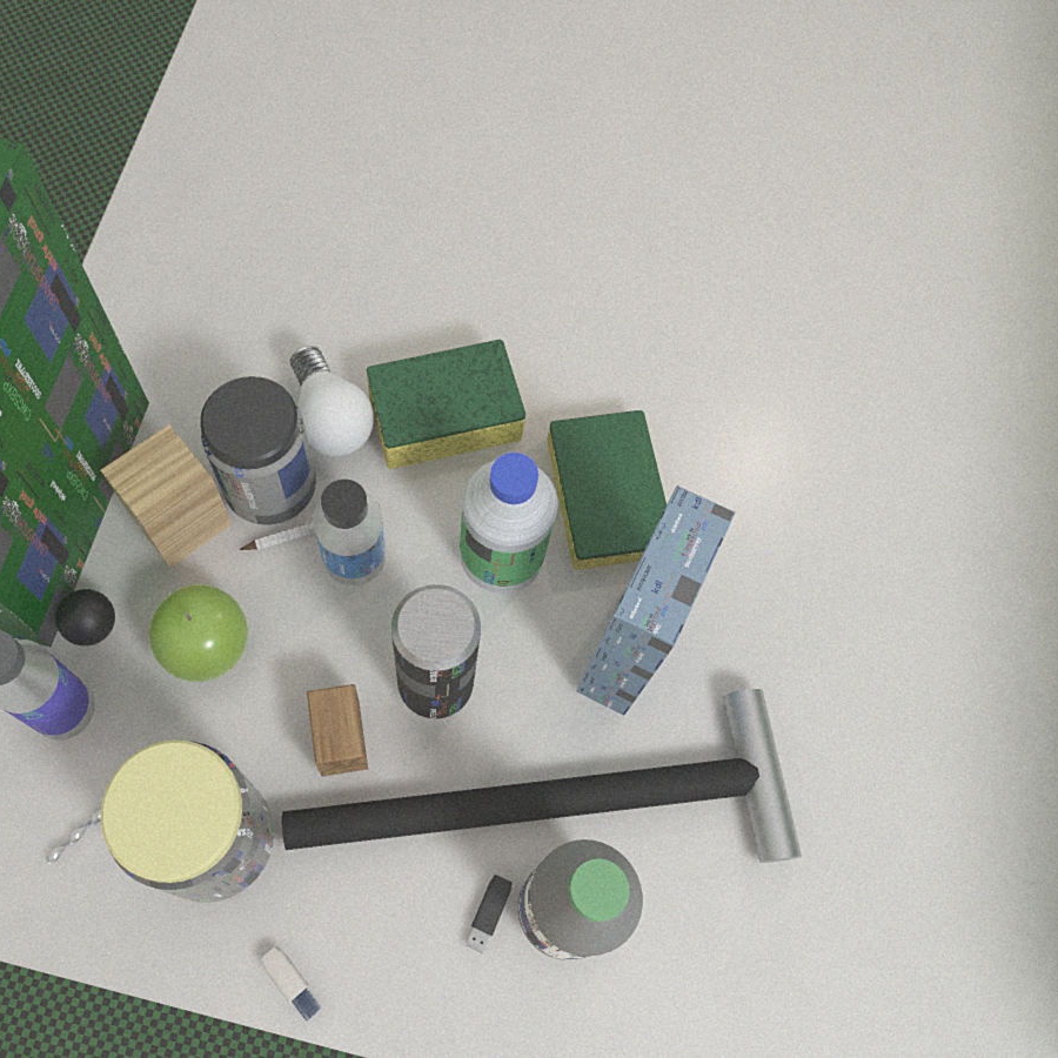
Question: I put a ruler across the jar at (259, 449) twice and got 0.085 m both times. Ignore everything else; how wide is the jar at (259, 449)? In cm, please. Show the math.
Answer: Real size = 8.5 cm, as given
So the width is 8.5 cm.
